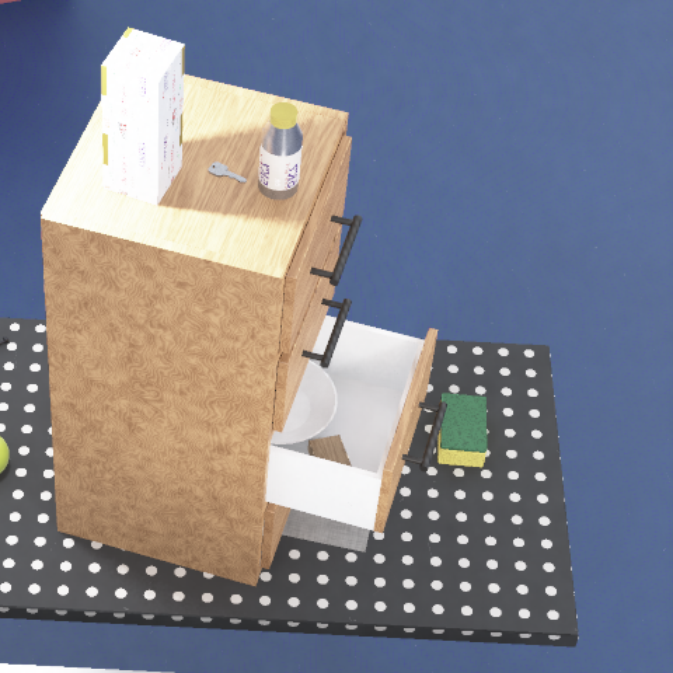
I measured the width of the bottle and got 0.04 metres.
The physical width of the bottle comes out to 0.04 metres.
